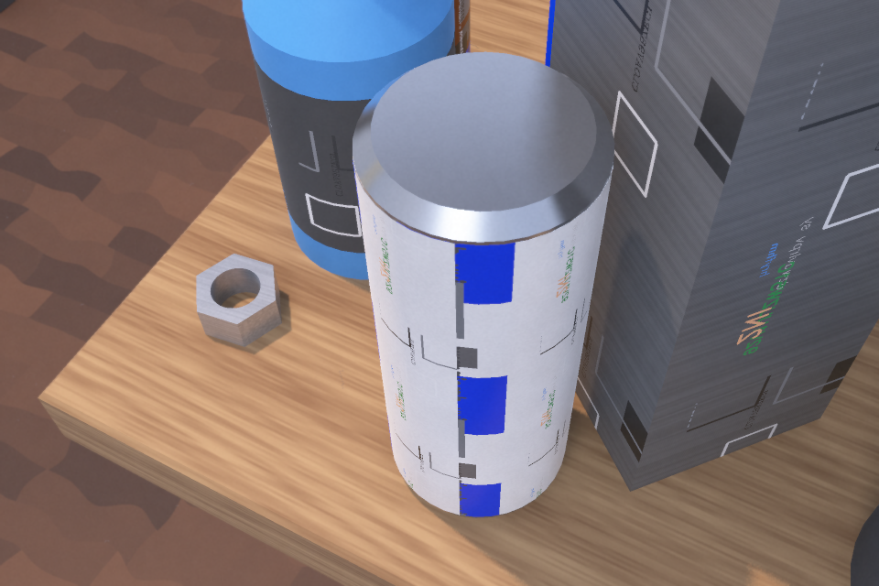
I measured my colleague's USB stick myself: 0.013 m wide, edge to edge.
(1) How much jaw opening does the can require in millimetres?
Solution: Roughly 51 mm
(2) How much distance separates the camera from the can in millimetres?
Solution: Roughly 190 mm
